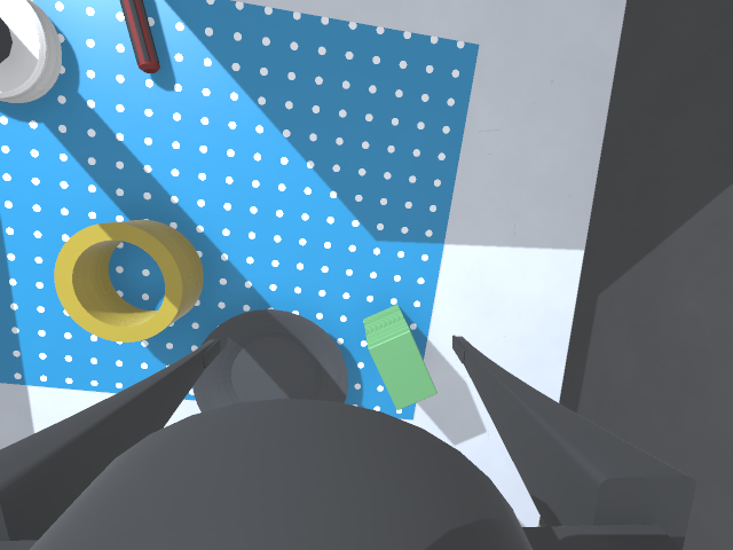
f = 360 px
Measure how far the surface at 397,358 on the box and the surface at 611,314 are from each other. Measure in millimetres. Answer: My estimate is 296 millimeters.
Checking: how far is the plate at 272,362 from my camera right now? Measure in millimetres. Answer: Approximately 378 millimeters.
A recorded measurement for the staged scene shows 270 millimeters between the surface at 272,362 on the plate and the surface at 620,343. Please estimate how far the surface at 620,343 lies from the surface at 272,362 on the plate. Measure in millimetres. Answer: 270 millimeters
